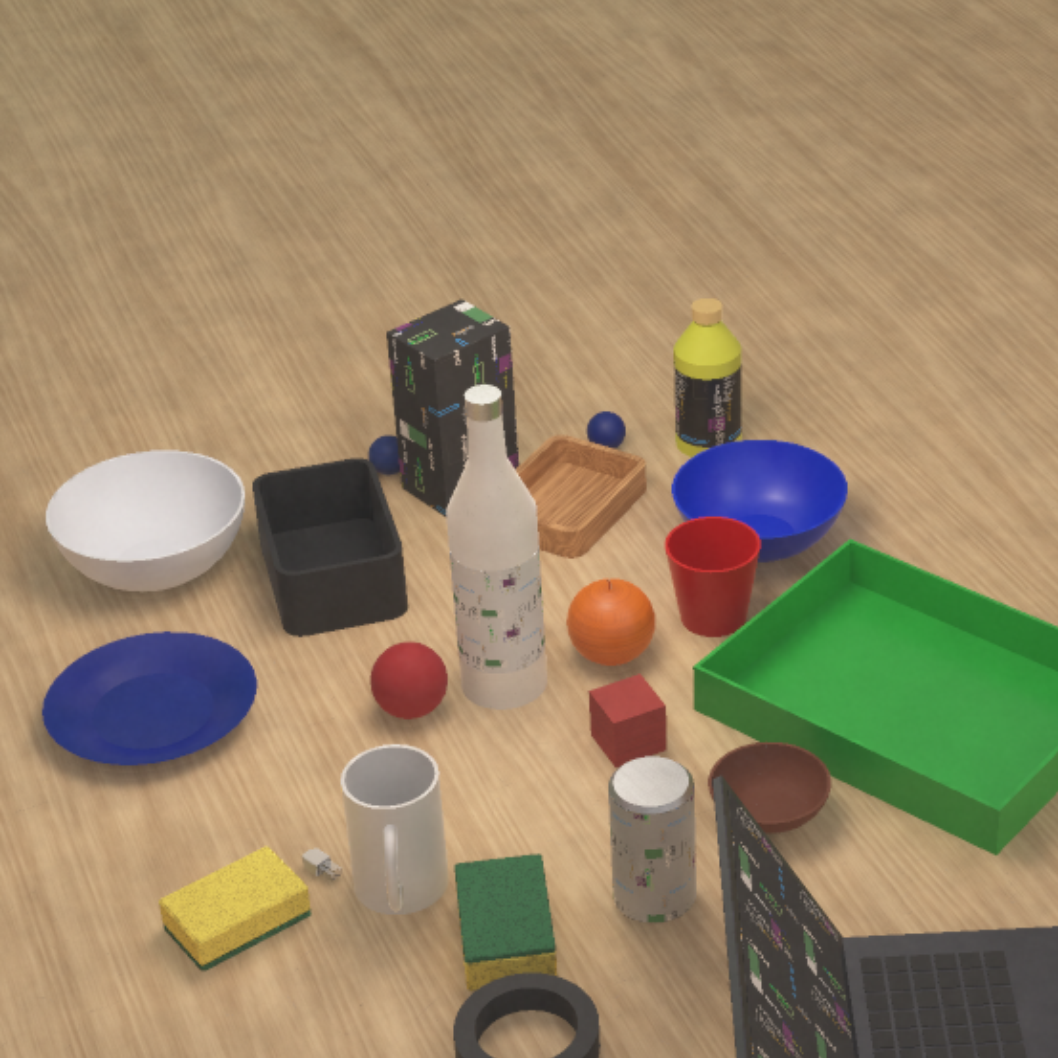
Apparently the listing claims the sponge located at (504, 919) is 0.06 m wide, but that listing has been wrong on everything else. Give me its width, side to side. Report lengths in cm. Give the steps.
Depth ≈ 187.7 cm
Edges: (461, 927), (550, 916)
Size in pixels = √((550 - 461)² + (927 - 916)²) = 90 px
Focal length ≈ 2450 px
True size = depth × size in pixels / focal length = 187.7 × 90 / 2450 = 6.9 cm
